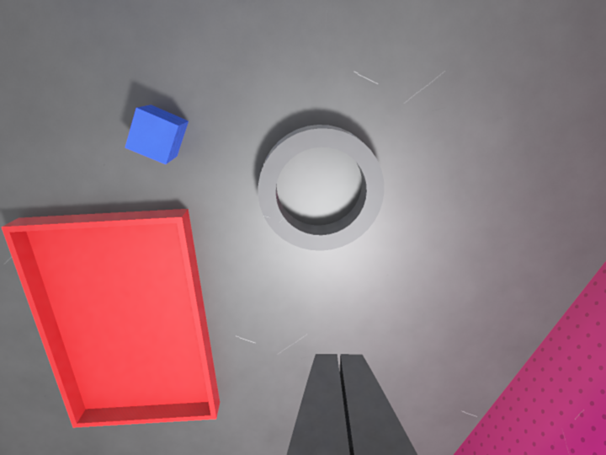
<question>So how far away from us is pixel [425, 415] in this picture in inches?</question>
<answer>Approximately 18 in.</answer>
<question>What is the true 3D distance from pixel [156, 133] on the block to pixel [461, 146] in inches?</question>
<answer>Approximately 10 in.</answer>
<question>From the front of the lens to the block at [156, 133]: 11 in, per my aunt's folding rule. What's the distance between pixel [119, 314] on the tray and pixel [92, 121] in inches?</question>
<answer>Approximately 7 in.</answer>
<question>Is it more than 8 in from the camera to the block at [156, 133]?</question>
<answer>Yes.</answer>
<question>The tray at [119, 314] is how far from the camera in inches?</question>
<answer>Approximately 14 in.</answer>
